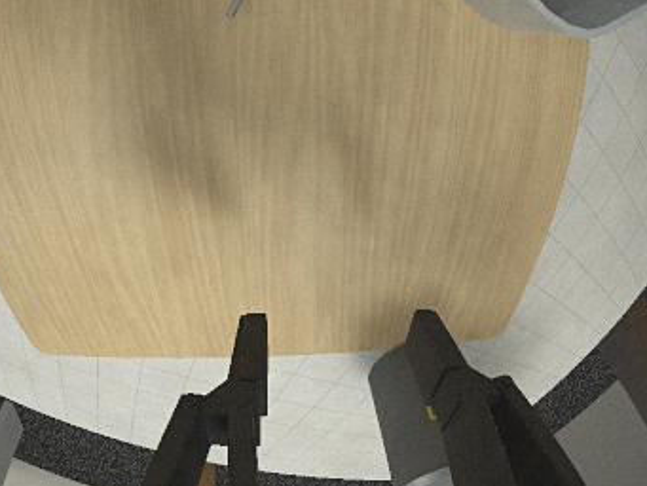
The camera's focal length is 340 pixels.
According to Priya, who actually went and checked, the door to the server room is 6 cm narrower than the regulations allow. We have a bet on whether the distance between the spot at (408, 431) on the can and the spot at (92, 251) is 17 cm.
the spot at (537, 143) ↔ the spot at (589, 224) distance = 9.9 cm.
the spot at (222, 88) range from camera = 14.3 cm.
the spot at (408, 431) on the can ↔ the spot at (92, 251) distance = 22.9 cm.
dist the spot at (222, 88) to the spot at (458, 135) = 12.3 cm.
